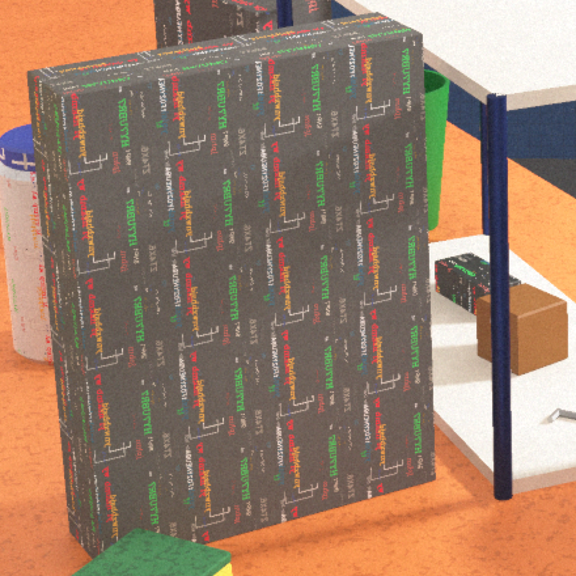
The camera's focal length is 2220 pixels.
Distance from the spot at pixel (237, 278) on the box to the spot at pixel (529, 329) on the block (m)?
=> 0.27
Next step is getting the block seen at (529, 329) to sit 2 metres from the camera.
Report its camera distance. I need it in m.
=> 1.42
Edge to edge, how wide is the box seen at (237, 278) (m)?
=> 0.22
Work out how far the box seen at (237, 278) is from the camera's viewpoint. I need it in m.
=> 1.21
